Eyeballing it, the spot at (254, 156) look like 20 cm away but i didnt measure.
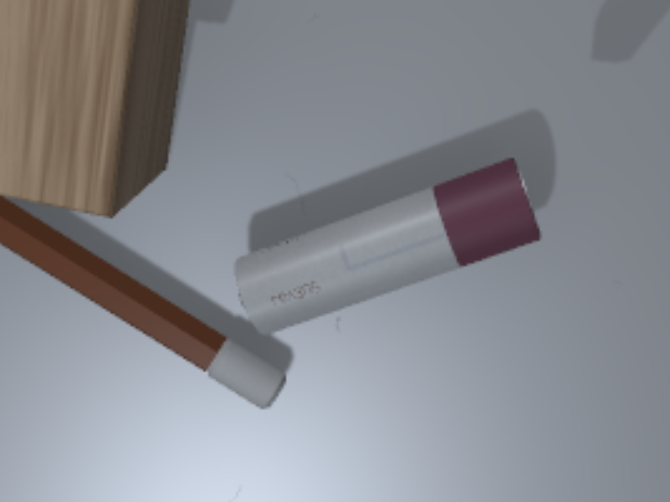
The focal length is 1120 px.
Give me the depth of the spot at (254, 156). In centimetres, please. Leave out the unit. 19.5
